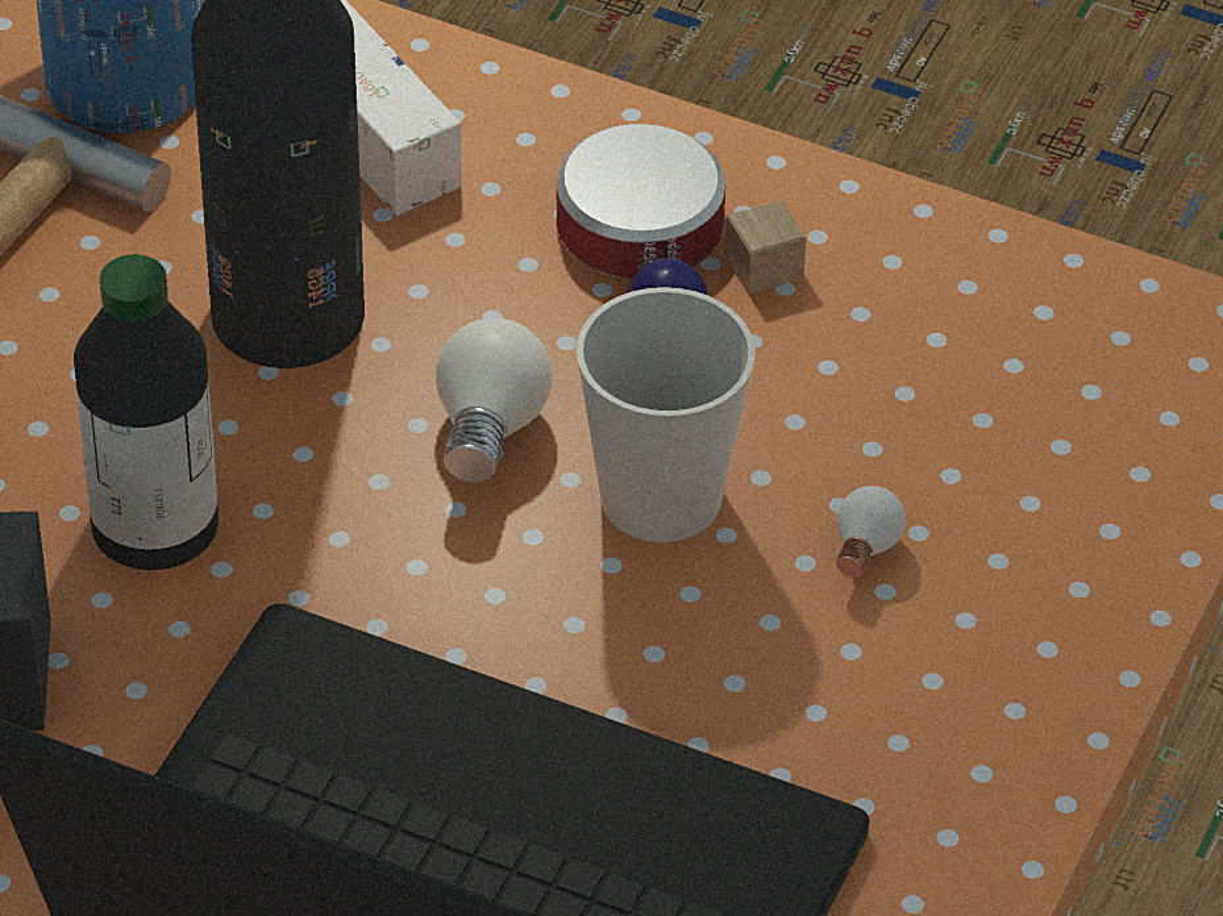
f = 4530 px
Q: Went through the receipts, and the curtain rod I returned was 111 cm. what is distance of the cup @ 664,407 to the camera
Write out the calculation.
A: Real size ≈ 11.9 cm
Opposite edges: (655, 288), (695, 534)
Size in the image = √((695 − 655)² + (534 − 288)²) = 249 px
Distance from the camera = focal length × real size ÷ size in the image = 4530 × 11.9 ÷ 249 = 216.5 cm
